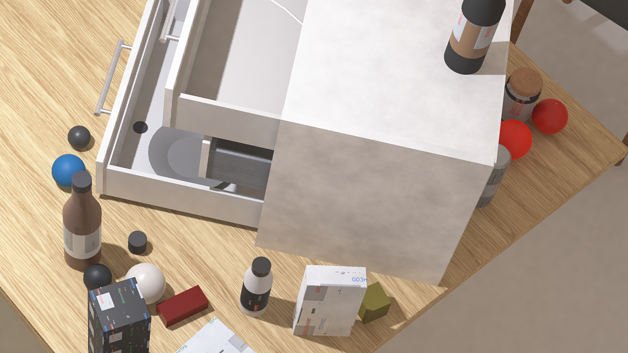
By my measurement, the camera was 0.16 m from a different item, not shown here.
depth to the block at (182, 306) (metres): 2.08
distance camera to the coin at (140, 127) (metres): 2.26
